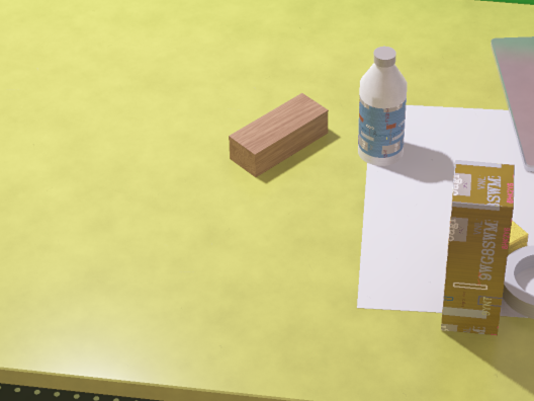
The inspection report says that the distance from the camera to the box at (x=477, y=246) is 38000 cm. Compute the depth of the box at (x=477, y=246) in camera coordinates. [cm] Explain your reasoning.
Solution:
38000 cm can't be right, so I'll go by the picture.
Real size ≈ 6.9 cm
Endpoints: (448, 244), (508, 250)
Apparent size = sqrt((508 - 448)^2 + (250 - 244)^2) = 60 px
Focal length ≈ 1400 px
Distance = focal length * real size / apparent size = 1400 * 6.9 / 60 = 161.0 cm
